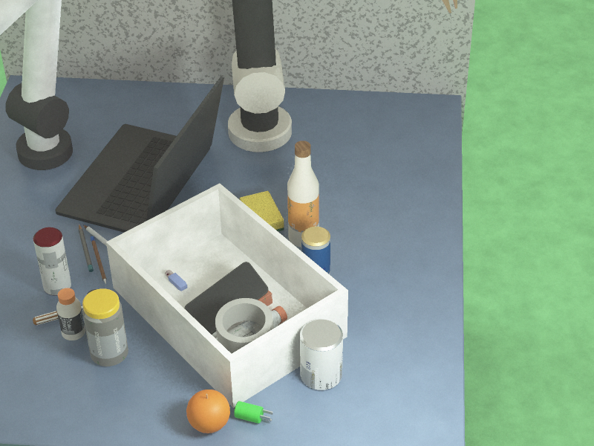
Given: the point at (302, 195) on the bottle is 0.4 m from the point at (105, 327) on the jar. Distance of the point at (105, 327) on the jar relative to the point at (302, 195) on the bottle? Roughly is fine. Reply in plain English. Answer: I get 0.4 m.
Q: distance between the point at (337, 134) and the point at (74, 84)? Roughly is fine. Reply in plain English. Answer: It comes to 0.5 m.
